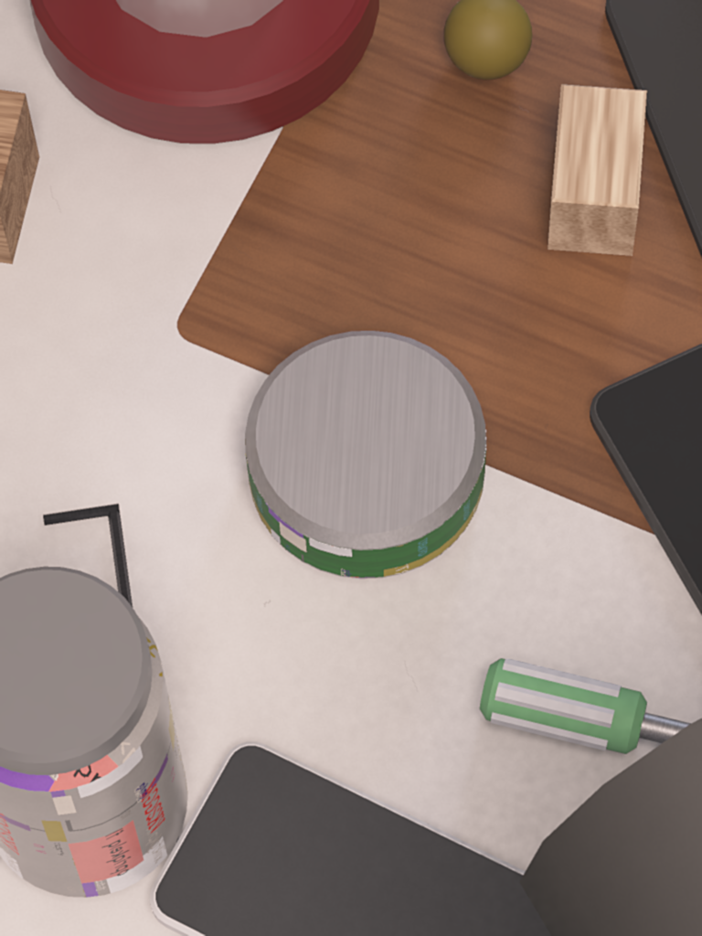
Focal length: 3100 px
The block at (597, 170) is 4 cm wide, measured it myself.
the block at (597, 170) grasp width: 4 cm
